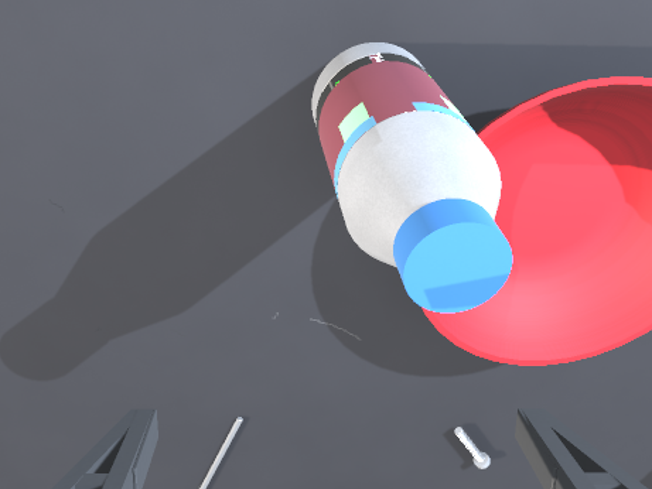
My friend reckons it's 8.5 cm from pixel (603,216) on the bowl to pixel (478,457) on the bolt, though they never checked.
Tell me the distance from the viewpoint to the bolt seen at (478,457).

The bolt seen at (478,457) has a depth from the camera of 41.8 cm.

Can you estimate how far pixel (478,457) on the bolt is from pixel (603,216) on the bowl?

As the crow flies, pixel (603,216) on the bowl to pixel (478,457) on the bolt is 16.9 cm.

